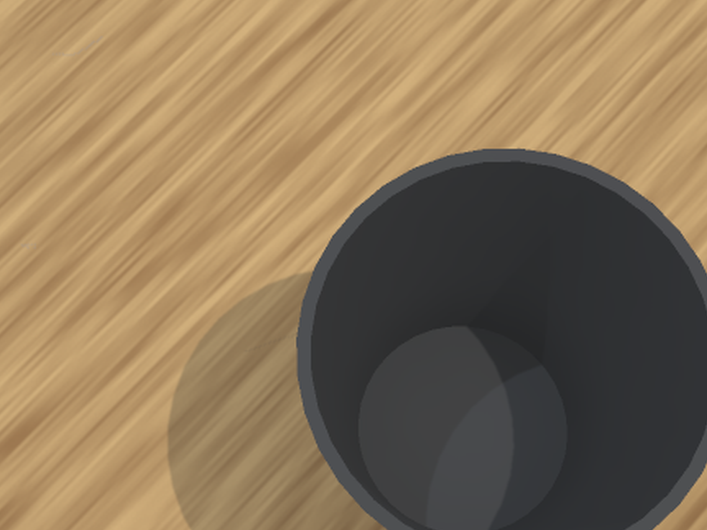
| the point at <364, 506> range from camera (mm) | 299 |
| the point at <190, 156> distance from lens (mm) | 429 |
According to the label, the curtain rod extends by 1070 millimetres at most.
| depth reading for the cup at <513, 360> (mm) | 412 |
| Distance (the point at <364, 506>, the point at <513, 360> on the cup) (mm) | 122 |
